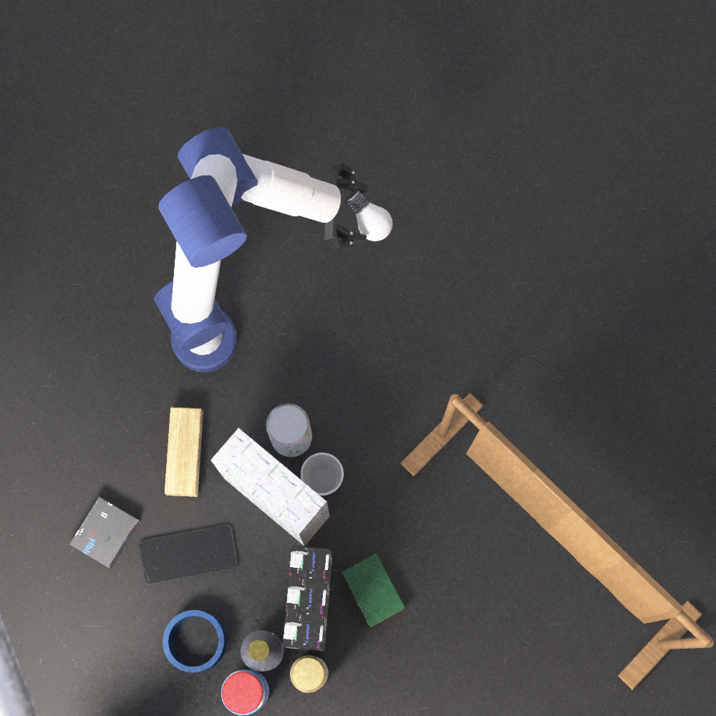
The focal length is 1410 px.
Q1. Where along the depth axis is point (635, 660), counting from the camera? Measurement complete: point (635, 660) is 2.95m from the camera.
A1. The answer is 2.95m.

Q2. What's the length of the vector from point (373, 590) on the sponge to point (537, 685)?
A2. It comes to 0.4m.

